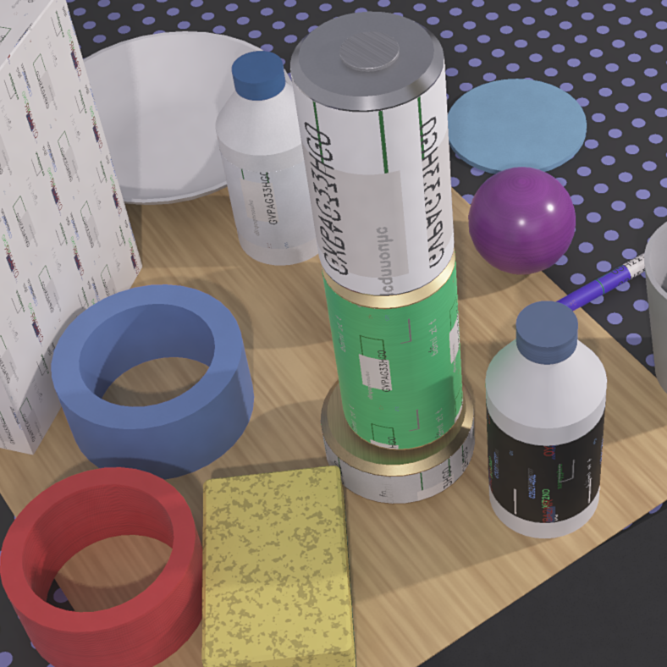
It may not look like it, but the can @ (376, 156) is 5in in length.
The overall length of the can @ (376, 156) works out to 5in.
